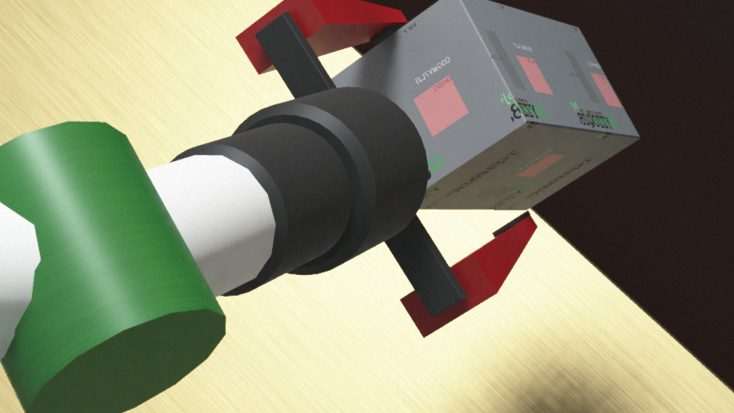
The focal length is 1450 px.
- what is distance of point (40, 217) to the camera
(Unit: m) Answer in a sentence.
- The depth is 0.36 m.
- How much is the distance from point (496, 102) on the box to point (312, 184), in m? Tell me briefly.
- ~0.173 m
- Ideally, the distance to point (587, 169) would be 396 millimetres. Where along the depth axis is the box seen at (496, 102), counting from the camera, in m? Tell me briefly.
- Looks like 0.61 m.
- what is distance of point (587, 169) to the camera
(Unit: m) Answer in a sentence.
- That's 0.733 m.
